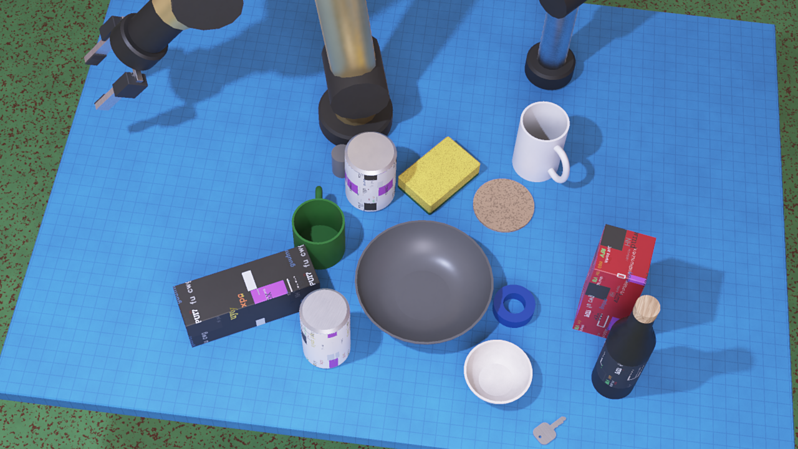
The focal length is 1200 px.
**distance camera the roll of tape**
Roughly 1.7 meters.

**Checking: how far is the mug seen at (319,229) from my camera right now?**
About 1.75 meters from the camera.

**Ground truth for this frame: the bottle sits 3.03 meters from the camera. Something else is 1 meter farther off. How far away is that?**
That comes to 4.03 meters.

